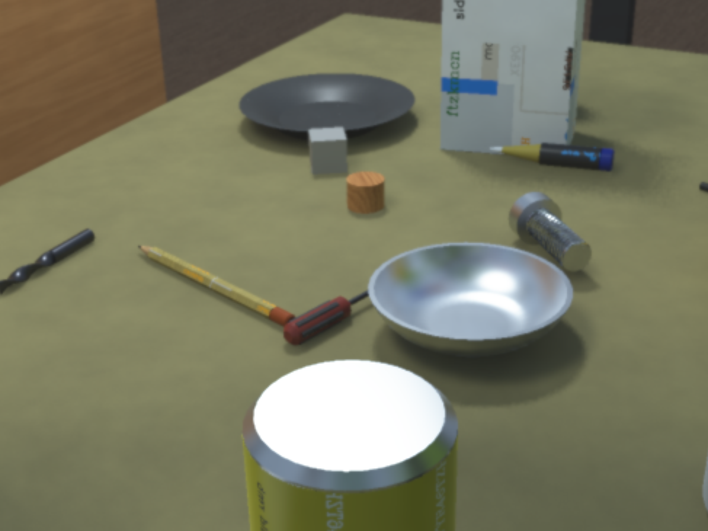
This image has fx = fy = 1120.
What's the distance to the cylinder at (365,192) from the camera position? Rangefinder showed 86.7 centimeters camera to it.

According to the information above, 86.7 centimeters.

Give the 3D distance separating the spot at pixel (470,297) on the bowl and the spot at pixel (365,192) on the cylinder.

Straight line: 16.2 centimeters.

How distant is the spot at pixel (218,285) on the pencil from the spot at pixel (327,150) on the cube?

22.4 centimeters

